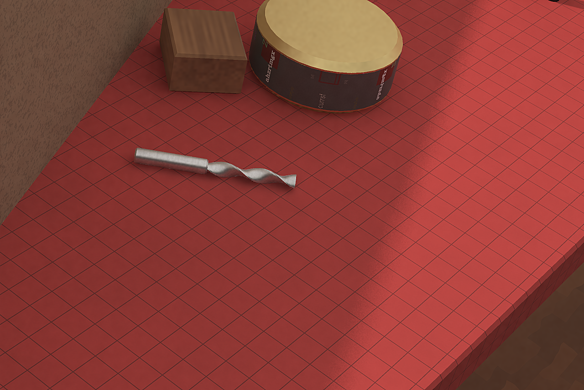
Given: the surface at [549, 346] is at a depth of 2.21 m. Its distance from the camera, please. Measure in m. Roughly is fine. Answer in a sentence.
The surface at [549, 346] is at a depth of 2.21 m.
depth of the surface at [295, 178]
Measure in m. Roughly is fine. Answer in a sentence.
The surface at [295, 178] has a depth from the camera of 0.9 m.
